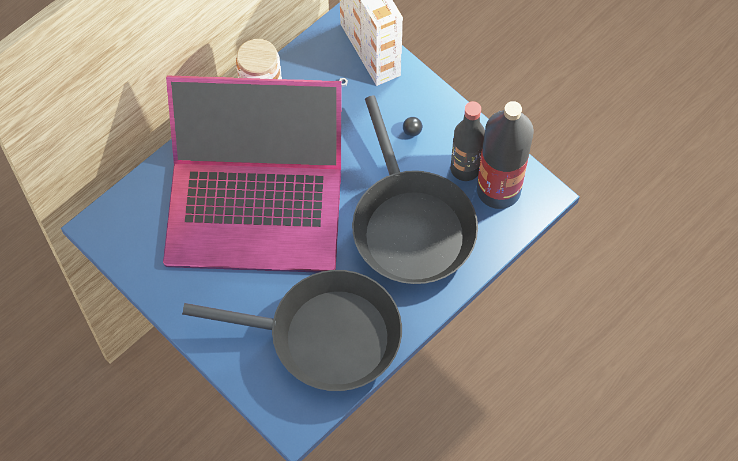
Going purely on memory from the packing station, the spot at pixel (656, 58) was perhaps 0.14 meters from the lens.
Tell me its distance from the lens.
Roughly 3.95 meters
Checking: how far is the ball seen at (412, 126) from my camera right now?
Roughly 2.8 meters
